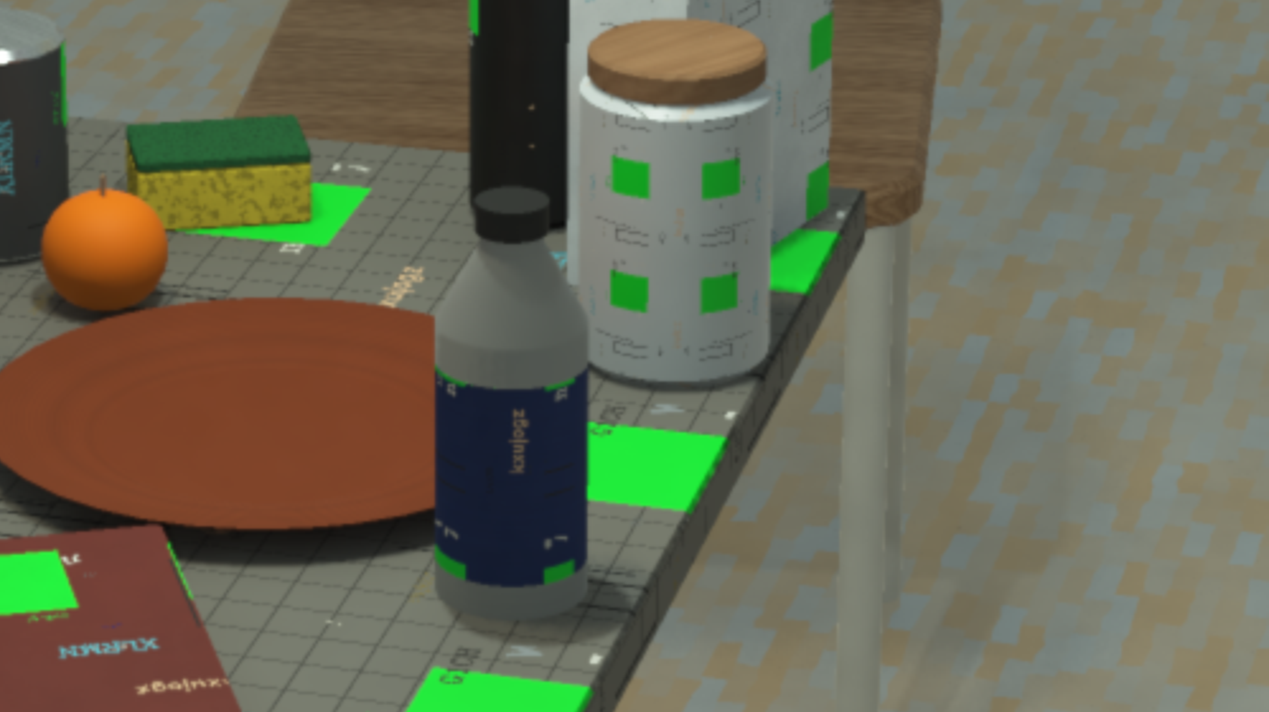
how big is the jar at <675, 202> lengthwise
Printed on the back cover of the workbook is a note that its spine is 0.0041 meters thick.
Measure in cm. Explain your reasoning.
Distance ≈ 229.6 cm
Edges: (672, 387), (678, 19)
Apparent size = sqrt((678 - 672)^2 + (387 - 19)^2) = 368 px
Focal length ≈ 5100 px
Real size = distance * apparent size / focal length = 229.6 * 368 / 5100 = 16.6 cm
